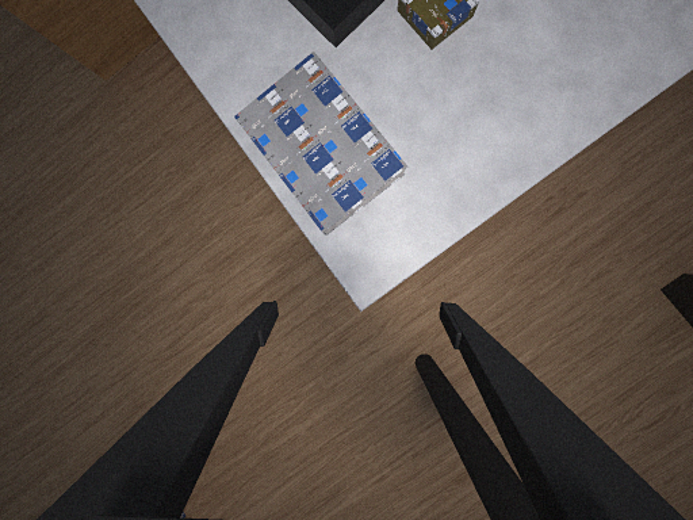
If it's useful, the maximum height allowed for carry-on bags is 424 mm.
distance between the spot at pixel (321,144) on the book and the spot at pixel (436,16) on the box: 257 mm
